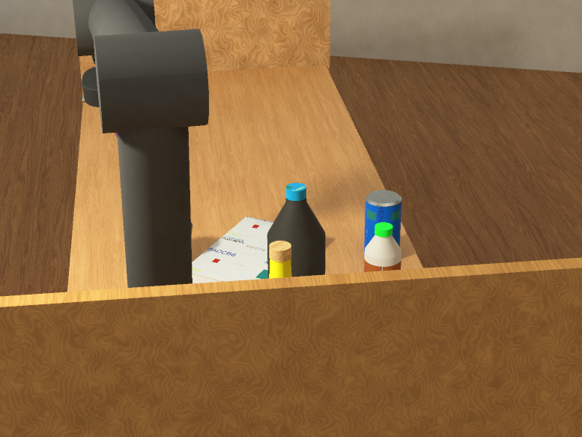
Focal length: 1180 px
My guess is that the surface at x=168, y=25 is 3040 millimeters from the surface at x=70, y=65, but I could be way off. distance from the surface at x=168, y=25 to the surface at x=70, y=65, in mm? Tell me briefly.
It's about 2286 millimeters.
